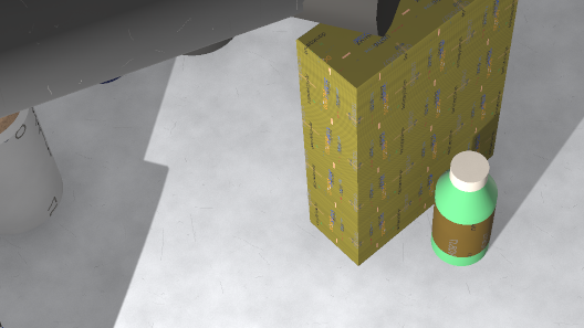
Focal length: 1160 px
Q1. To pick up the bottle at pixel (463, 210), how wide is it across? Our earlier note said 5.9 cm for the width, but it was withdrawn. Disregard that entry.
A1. 4.8 cm.

